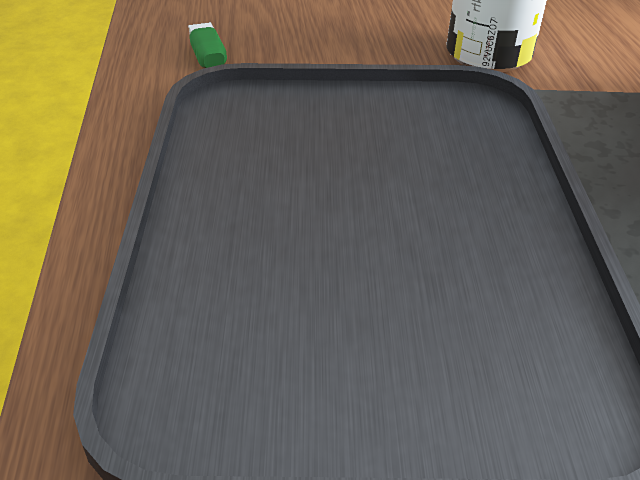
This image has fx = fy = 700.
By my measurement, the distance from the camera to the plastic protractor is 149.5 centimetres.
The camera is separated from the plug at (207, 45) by 48.2 centimetres.
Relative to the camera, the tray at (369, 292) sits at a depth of 32.1 centimetres.
